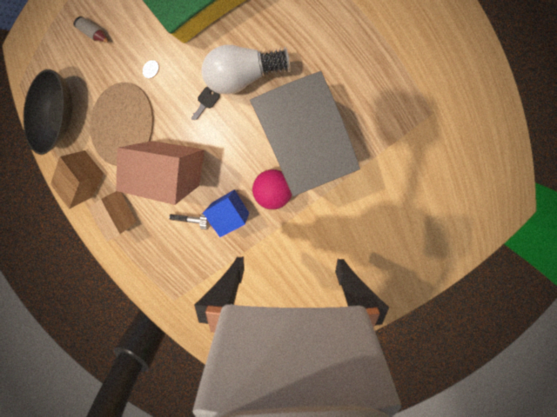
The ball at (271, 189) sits 20.8 centimetres from the camera.
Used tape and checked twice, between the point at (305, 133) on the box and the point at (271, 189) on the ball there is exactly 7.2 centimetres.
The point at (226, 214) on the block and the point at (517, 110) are 46.8 centimetres apart.
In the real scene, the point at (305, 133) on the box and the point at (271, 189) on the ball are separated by 7.2 centimetres, point to point.
